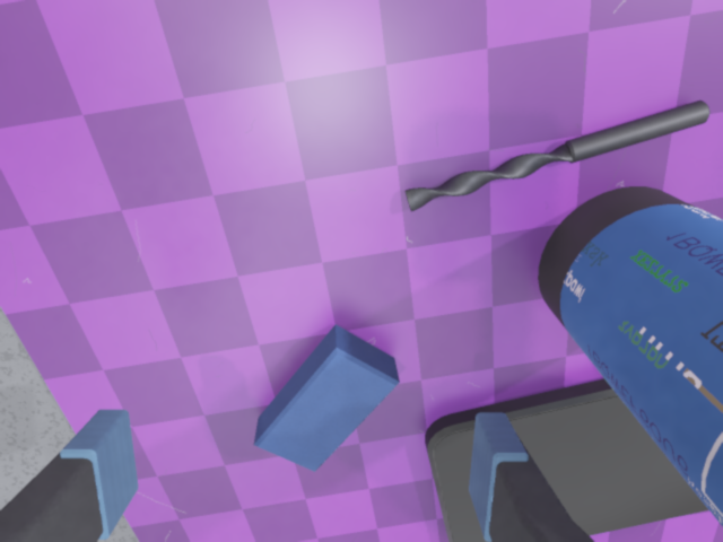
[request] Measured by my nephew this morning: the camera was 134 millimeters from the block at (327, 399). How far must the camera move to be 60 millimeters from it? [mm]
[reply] 74 millimeters
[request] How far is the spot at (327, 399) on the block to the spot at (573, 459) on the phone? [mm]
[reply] approx. 89 millimeters
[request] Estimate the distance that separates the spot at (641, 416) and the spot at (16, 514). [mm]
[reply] approx. 111 millimeters
